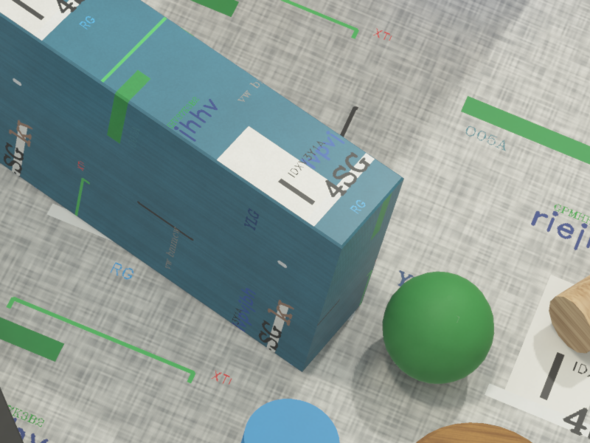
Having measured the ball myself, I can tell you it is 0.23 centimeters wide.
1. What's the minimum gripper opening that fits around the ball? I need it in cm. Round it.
It looks closer to 4 centimeters, so I'd double-check that 0.23 centimeters.
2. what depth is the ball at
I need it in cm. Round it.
about 112 centimeters
